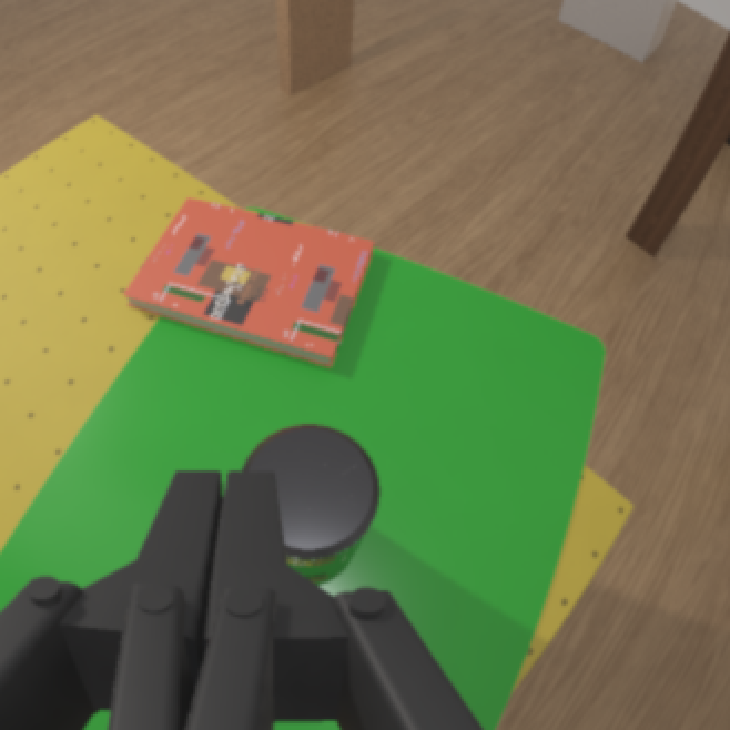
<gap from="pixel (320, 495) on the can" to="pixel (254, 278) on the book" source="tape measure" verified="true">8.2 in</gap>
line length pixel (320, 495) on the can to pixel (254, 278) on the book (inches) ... 8.2
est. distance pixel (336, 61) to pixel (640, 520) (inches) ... 58.9
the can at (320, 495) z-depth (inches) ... 8.2
